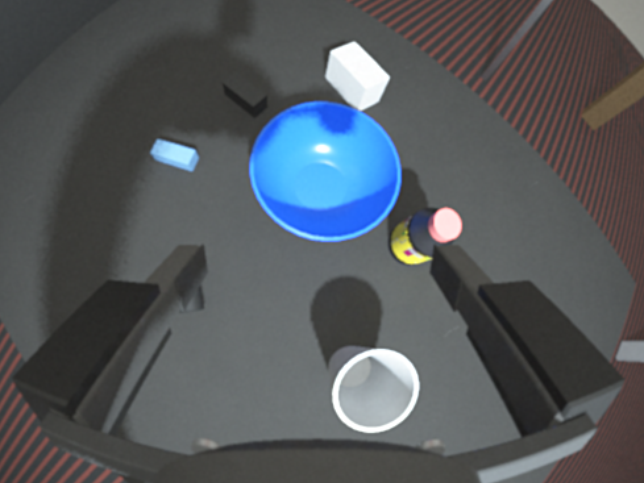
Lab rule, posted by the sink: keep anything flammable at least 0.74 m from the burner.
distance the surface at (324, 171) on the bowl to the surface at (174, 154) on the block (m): 0.19
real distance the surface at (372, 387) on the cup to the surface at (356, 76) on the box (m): 0.38
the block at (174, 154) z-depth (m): 0.36
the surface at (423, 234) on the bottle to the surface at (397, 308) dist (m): 0.11
